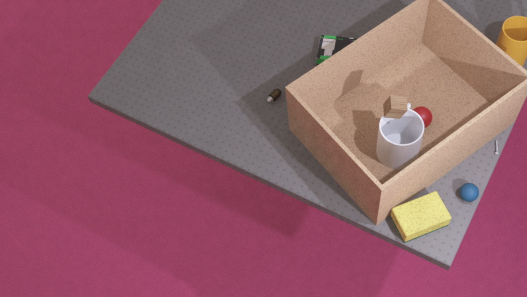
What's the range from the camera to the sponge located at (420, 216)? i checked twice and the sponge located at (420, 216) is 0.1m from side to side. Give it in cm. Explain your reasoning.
True span = 10.0 cm (from the question)
Edges: (414, 199), (427, 233)
Span in pixels = sqrt((427 - 414)**2 + (233 - 199)**2) = 36 px
Focal length ~ 670 px
Depth = focal length * true span / span in pixels = 670 * 10.0 / 36 = 186.1 cm
